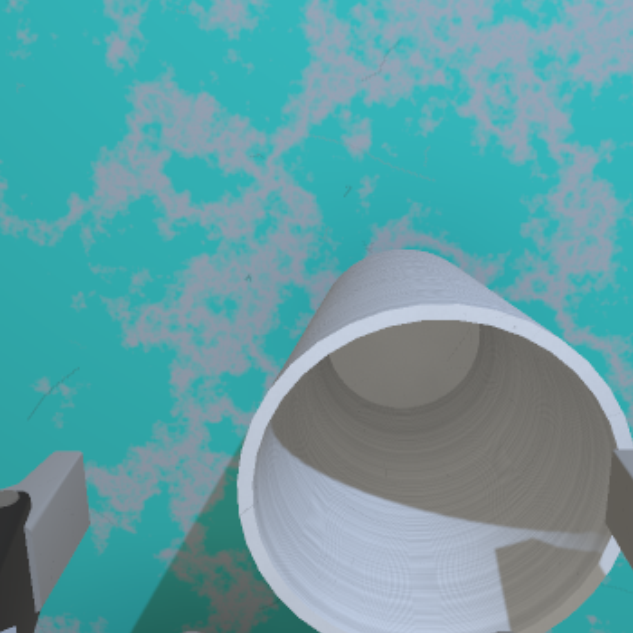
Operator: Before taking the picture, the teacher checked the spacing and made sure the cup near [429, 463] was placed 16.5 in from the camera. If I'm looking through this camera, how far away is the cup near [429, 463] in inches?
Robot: 16.5 in.
